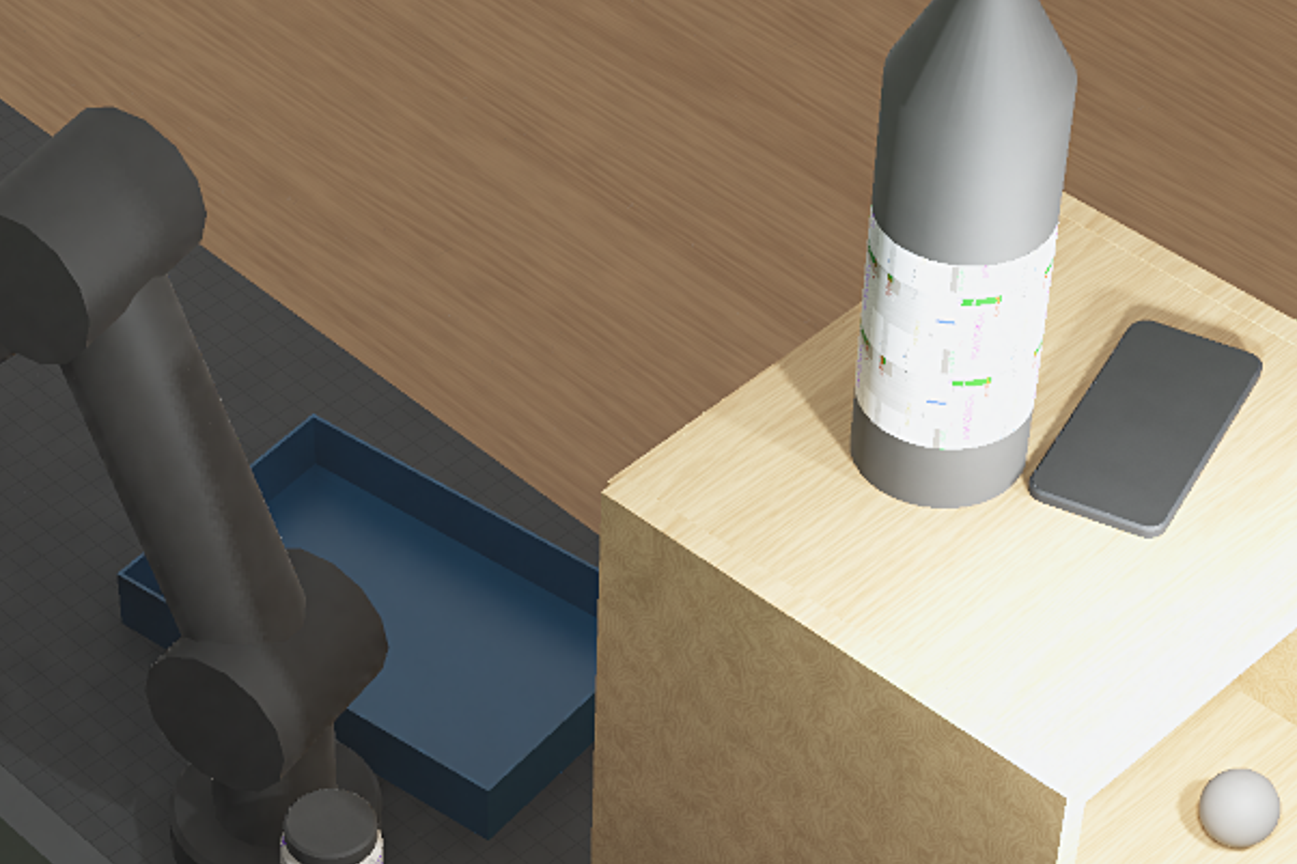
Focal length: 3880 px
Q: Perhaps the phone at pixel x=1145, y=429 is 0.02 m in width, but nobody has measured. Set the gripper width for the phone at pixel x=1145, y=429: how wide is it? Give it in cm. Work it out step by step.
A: Distance from the camera ≈ 193.9 cm
Edges: (1085, 391), (1205, 464)
Span in pixels = sqrt((1205 - 1085)^2 + (464 - 391)^2) = 140 px
Physical span = distance from the camera * span in pixels / focal length = 193.9 * 140 / 3880 = 7.0 cm
